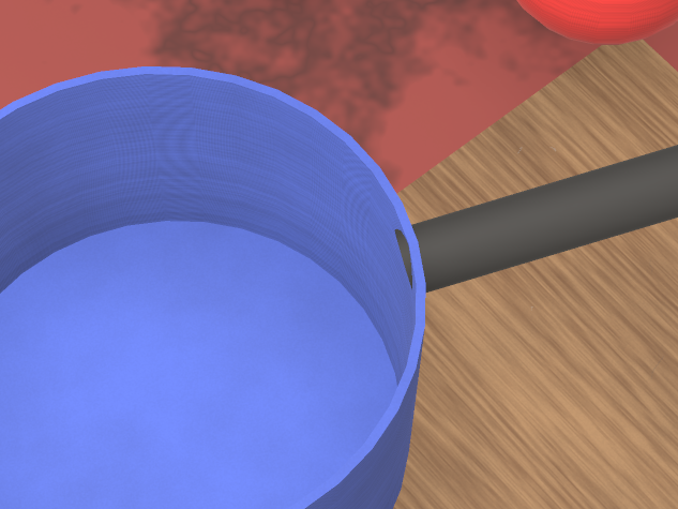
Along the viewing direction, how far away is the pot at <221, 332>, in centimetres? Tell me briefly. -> 77.1 cm, roughly.
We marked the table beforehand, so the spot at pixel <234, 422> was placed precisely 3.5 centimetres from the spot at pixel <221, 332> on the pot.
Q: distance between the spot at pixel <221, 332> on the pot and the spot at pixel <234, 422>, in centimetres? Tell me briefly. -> According to the information above, 3.5 cm.
